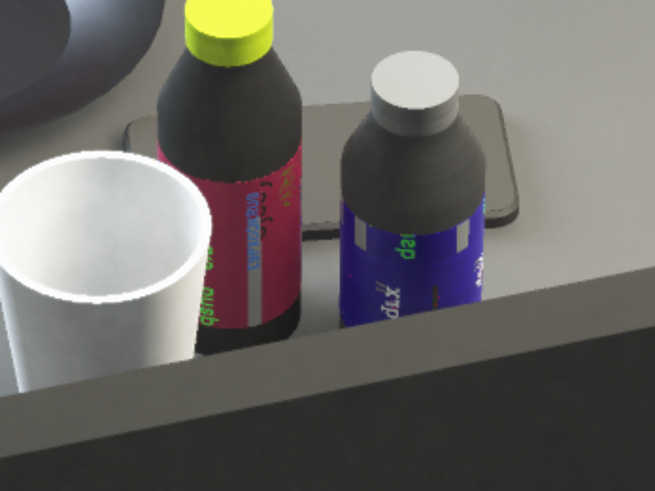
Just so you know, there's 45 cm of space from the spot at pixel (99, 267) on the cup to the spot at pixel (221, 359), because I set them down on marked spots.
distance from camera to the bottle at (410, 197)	145 cm.
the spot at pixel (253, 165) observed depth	146 cm.
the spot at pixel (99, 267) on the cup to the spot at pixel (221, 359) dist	45 cm.
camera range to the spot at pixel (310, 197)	154 cm.
